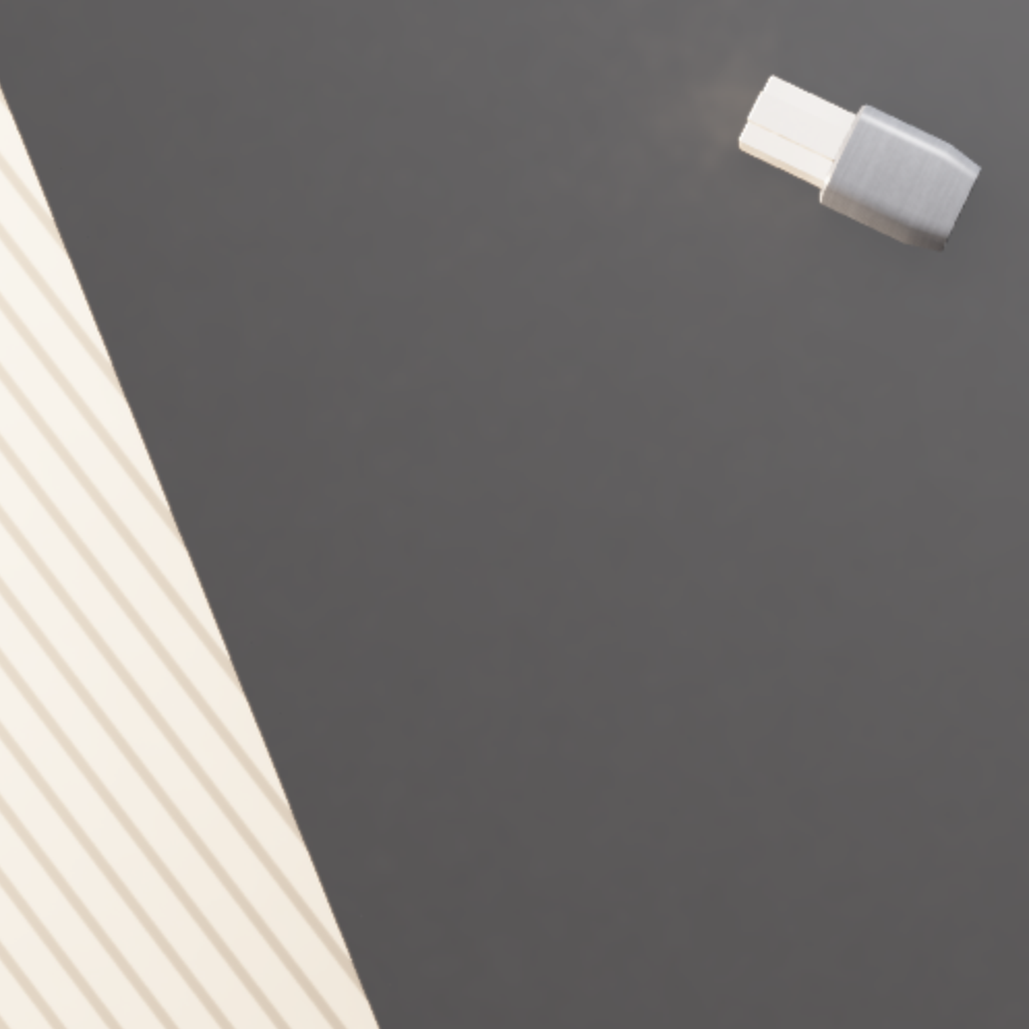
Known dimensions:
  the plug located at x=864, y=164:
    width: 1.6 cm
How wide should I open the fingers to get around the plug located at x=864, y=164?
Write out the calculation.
True size ≈ 1.6 cm (from the question)
So the width is 1.6 cm.
